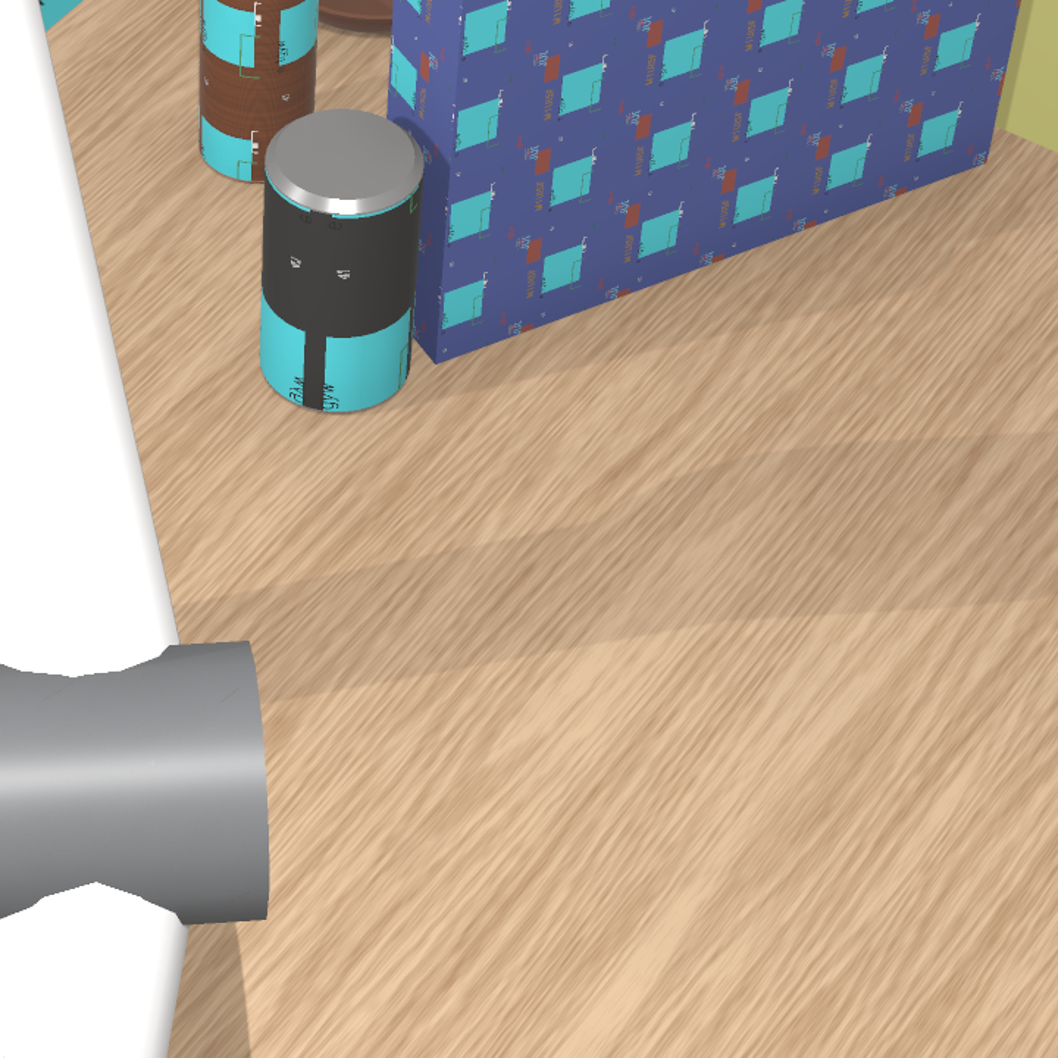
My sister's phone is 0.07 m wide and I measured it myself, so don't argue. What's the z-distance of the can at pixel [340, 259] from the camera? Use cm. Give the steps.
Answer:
Real size: about 6.5 cm
Edges: (261, 258), (416, 263)
Apparent size = sqrt((416 - 261)^2 + (263 - 258)^2) = 155 px
Focal length: about 3660 px
Distance from the camera = focal length * real size / apparent size = 3660 * 6.5 / 155 = 153.5 cm
